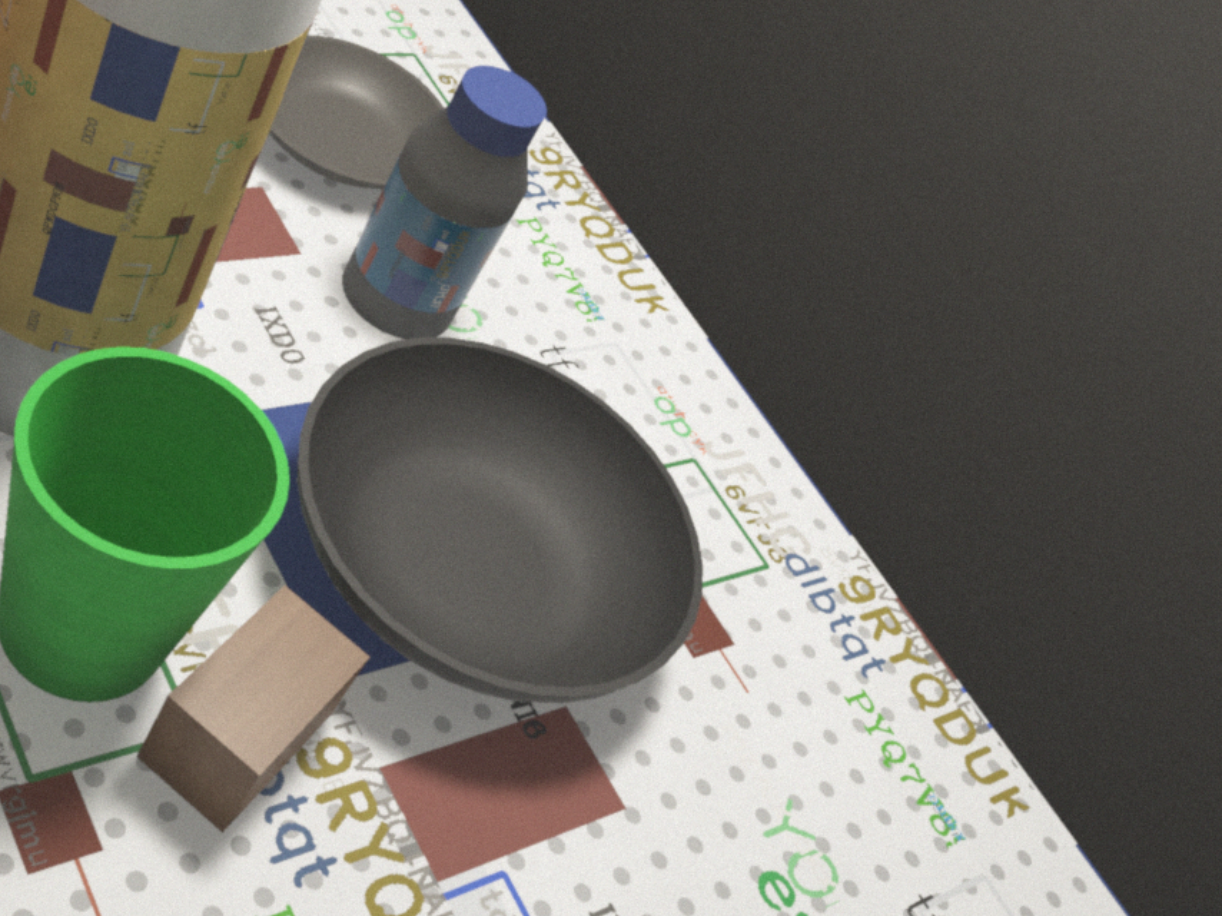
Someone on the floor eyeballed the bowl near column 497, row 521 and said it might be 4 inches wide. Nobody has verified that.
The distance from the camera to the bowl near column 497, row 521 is 20 inches.
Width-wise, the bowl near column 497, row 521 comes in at 5 inches.
